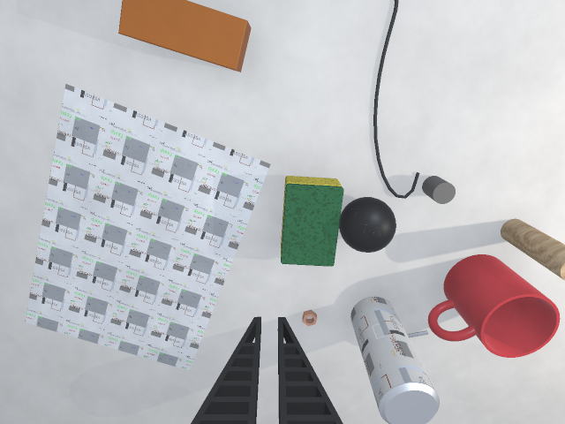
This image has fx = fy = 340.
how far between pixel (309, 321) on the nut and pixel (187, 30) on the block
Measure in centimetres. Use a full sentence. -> The segment joining pixel (309, 321) on the nut and pixel (187, 30) on the block has a length of 33.3 cm.
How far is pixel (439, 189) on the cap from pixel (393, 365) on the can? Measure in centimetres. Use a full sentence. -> The Euclidean distance from pixel (439, 189) on the cap to pixel (393, 365) on the can measures 17.2 cm.
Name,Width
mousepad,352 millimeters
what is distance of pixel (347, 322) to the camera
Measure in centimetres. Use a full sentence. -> Pixel (347, 322) is at a depth of 42.4 cm.
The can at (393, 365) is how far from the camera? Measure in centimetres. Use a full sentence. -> The can at (393, 365) has a depth from the camera of 30.9 cm.
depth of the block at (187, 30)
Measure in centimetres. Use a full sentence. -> The block at (187, 30) sits 27.5 cm from the camera.
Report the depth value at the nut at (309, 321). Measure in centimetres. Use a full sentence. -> The scene depth at the nut at (309, 321) is 41.8 cm.
